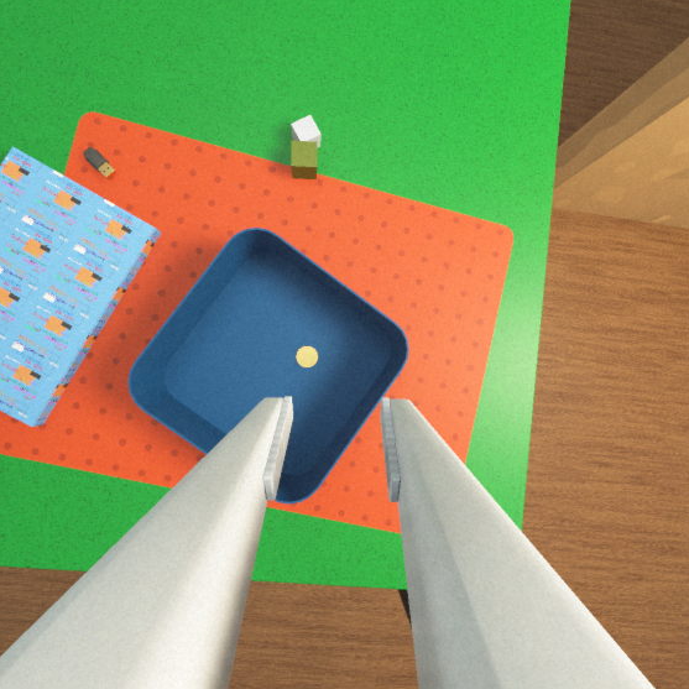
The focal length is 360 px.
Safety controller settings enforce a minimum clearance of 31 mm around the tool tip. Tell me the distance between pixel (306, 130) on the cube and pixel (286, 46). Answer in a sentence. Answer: That's roughly 114 mm.
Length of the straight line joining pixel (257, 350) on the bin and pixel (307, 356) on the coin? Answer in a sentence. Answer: My estimate is 54 mm.
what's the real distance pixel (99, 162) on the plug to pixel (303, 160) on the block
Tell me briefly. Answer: Straight line: 210 mm.
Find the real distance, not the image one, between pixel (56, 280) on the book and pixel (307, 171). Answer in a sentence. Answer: I'd say 278 mm.
